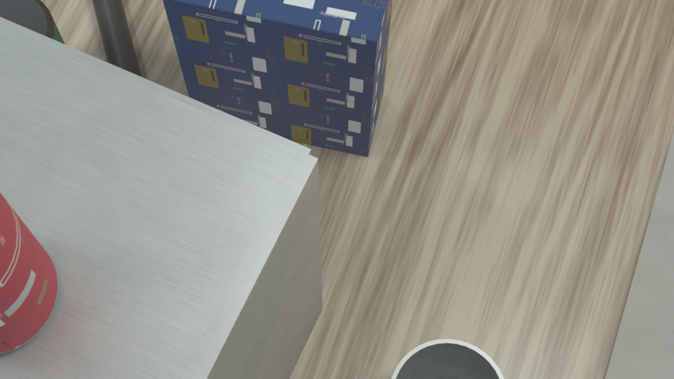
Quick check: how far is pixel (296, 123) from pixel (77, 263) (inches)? 13.9 inches
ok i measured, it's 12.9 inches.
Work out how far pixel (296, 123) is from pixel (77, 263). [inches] 12.9 inches
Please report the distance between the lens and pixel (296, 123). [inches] 32.7 inches
